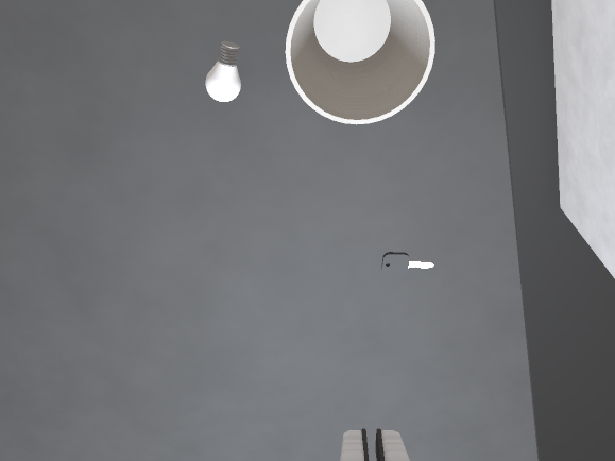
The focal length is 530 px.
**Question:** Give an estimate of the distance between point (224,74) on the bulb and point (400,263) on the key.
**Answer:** 23.8 cm

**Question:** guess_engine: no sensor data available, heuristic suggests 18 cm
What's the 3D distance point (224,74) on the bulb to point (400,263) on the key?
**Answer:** 23.8 cm

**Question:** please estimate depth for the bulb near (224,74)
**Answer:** 39.2 cm

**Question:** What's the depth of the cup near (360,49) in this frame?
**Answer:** 39.8 cm

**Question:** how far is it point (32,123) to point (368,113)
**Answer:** 28.1 cm

